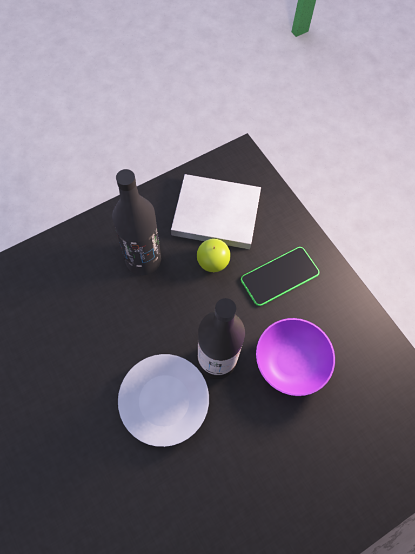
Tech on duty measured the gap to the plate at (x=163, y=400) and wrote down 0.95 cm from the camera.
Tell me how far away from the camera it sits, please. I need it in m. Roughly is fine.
Roughly 0.95 meters. The 0.95 cm figure must have the wrong number or unit.
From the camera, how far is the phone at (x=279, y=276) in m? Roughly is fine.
1.05 meters from the camera.
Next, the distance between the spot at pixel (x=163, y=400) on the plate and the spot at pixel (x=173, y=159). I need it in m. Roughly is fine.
1.39 meters
